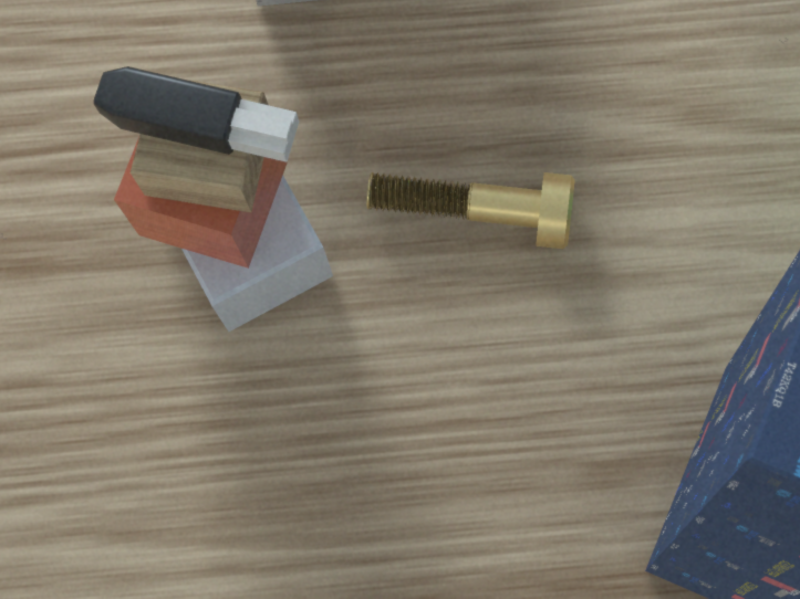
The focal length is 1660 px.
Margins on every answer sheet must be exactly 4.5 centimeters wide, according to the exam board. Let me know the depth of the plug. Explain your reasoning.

Real size ≈ 5.2 cm
Edges: (96, 91), (294, 137)
Size in the image = √((294 - 96)² + (137 - 91)²) = 203 px
Depth = focal length · real size / size in the image = 1660 · 5.2 / 203 = 42.5 cm
